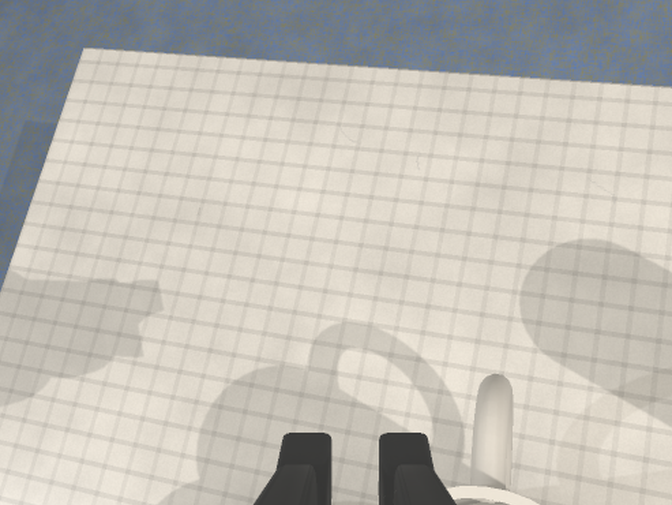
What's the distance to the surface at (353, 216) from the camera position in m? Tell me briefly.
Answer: The depth is 0.339 metres.
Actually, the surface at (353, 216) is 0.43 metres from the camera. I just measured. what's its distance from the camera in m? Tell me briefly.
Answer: Depth: 0.43 metres.
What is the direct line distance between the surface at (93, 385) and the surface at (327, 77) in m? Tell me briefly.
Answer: Straight line: 0.235 metres.
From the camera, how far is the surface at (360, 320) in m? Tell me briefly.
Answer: 0.408 metres from the camera.
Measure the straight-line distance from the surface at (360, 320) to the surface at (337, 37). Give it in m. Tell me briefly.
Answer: 1.125 metres
